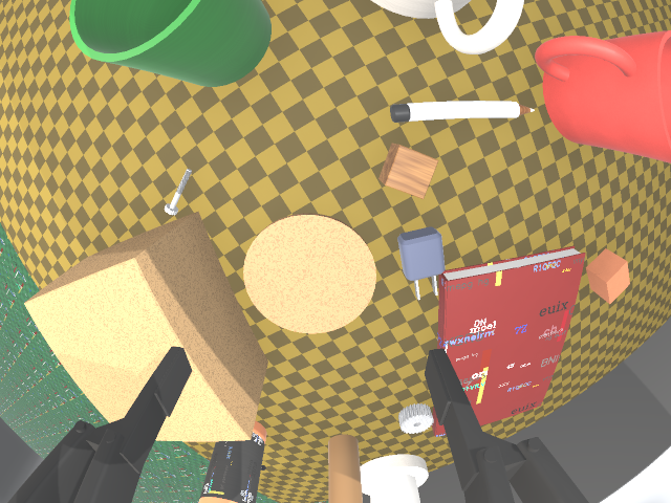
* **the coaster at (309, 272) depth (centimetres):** 20.3
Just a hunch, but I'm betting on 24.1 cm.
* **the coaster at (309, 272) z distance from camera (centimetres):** 20.3
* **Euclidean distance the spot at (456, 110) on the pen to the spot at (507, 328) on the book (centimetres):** 16.7
